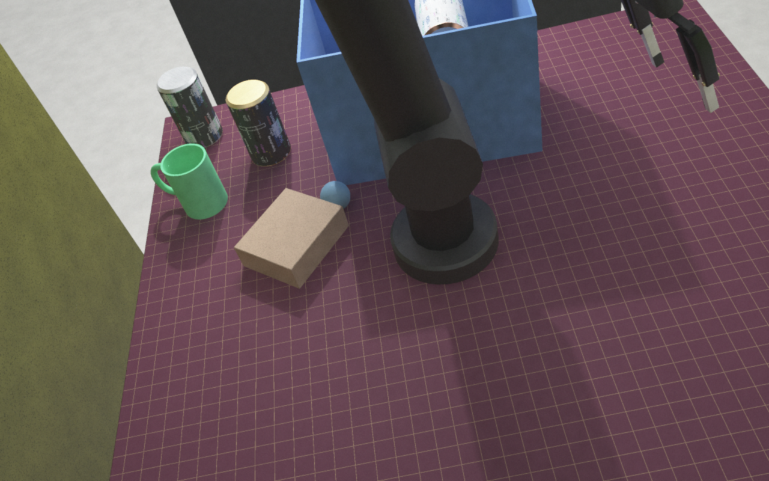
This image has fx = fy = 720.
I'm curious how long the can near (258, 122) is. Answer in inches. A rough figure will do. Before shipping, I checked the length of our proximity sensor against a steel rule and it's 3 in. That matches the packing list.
About 5 in, I think.
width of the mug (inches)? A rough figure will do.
Around 3 in, I'd say.
